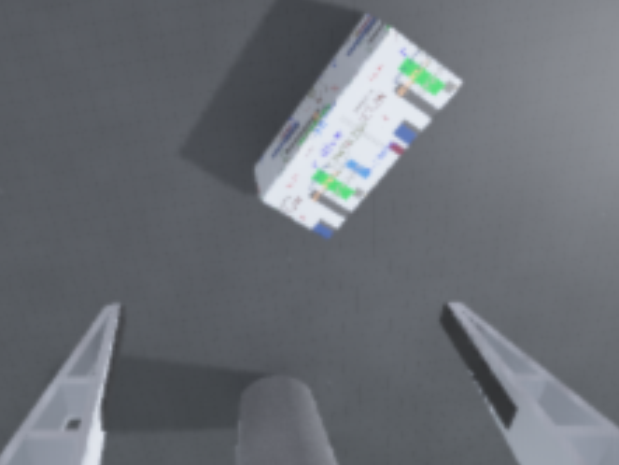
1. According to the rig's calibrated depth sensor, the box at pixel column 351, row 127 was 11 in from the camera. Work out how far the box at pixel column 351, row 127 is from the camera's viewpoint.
11 in
